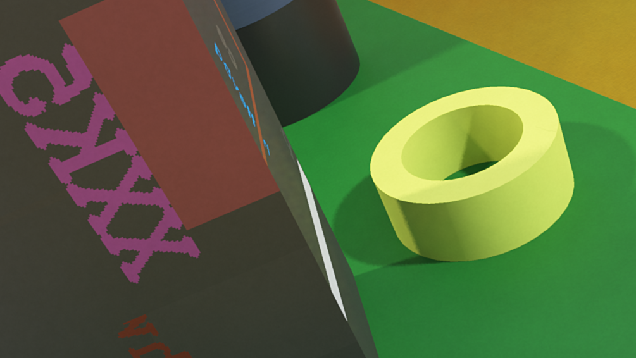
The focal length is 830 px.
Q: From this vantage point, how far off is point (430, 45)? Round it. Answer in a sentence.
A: It's 30 cm away.
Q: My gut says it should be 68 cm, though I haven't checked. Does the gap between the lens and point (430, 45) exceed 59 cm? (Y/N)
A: N
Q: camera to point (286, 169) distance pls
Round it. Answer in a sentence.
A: Point (286, 169) sits about 16 cm away.
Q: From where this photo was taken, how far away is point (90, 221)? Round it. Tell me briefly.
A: About 13 cm.
